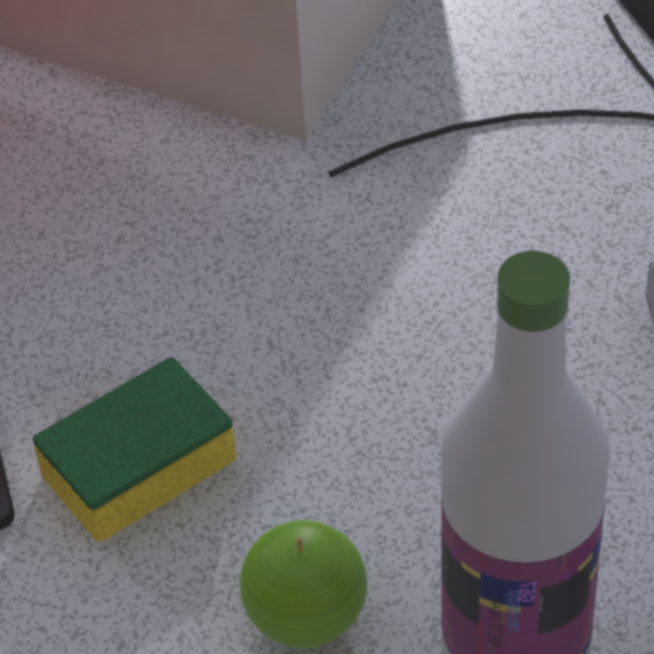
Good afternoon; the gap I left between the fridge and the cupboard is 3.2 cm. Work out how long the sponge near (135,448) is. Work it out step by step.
Distance ≈ 119.5 cm
Endpoints: (57, 495), (213, 400)
Size in the image = √((213 − 57)² + (495 − 400)²) = 183 px
Focal length ≈ 2200 px
Real size = distance × size in the image / focal length = 119.5 × 183 / 2200 = 9.9 cm
